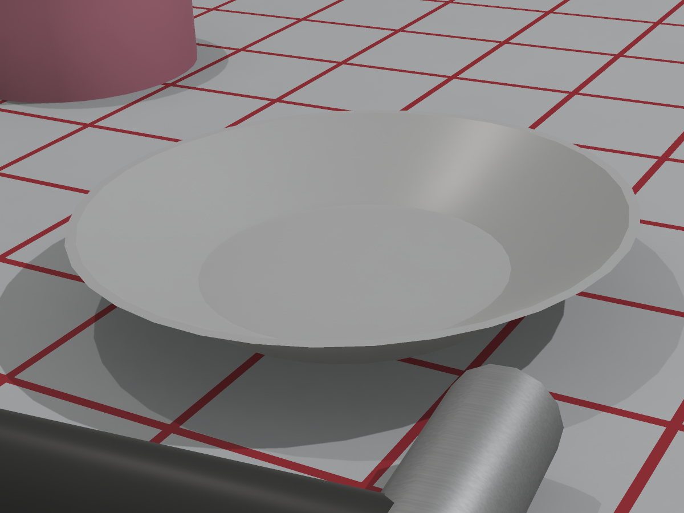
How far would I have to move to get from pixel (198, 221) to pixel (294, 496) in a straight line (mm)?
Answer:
171 mm.
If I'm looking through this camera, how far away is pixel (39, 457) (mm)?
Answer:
264 mm.
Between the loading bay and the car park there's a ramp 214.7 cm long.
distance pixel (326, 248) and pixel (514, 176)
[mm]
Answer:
65 mm.
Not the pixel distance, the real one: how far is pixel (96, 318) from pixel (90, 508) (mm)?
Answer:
117 mm.
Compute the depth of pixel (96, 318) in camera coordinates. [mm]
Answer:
367 mm.
